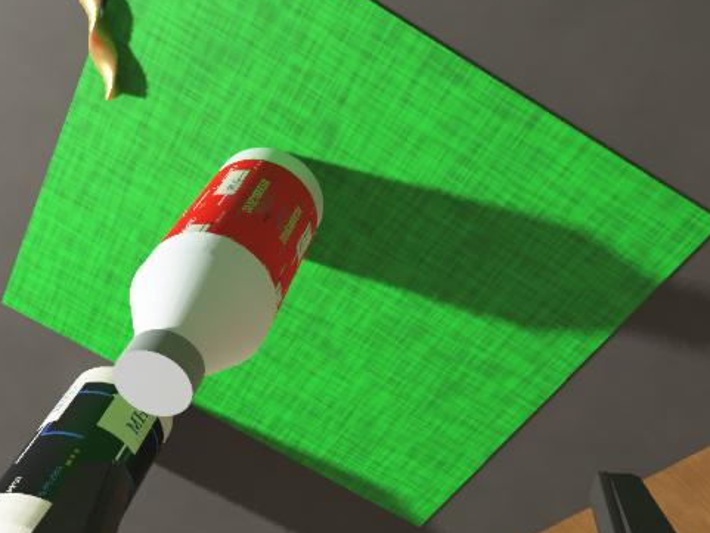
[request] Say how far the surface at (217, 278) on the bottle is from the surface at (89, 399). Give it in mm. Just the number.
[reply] 212
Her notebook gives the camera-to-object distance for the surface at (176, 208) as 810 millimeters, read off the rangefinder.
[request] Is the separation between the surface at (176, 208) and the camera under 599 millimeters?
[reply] No.
